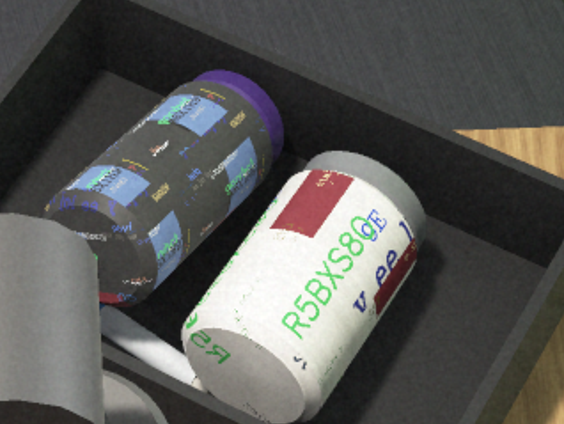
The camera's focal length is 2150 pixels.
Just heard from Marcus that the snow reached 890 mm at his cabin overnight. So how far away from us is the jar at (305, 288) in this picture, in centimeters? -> Around 102.7 centimeters.
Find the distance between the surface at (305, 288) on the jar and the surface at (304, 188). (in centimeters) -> Around 6.5 centimeters.
